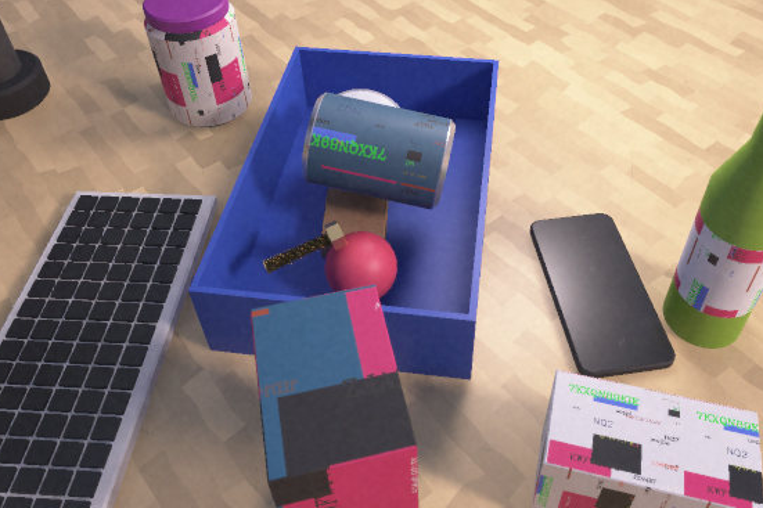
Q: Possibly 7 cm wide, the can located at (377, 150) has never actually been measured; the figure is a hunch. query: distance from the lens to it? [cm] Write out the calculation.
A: Physical span ≈ 7.1 cm
Edges: (367, 195), (386, 106)
Span in the image = √((386 − 367)² + (195 − 106)²) = 91 px
Focal length ≈ 730 px
Depth = focal length × physical span / span in the image = 730 × 7.1 / 91 = 57.0 cm
